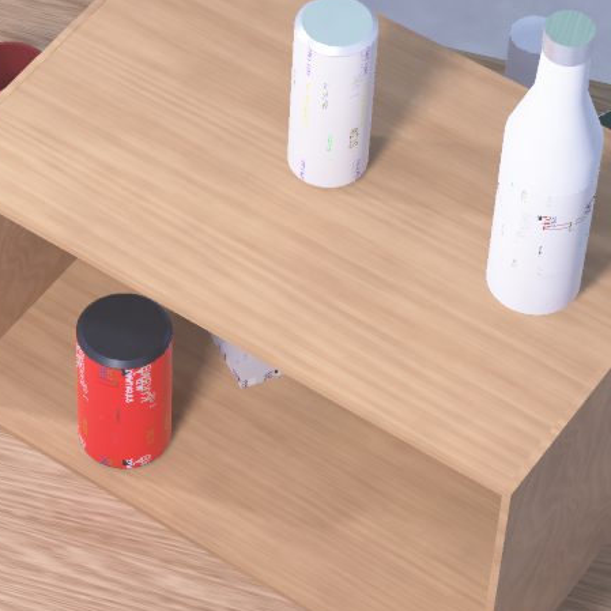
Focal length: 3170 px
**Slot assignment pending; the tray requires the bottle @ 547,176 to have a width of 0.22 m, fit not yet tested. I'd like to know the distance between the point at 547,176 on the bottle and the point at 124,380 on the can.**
Roughly 0.38 m

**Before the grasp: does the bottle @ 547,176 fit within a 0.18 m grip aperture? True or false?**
True

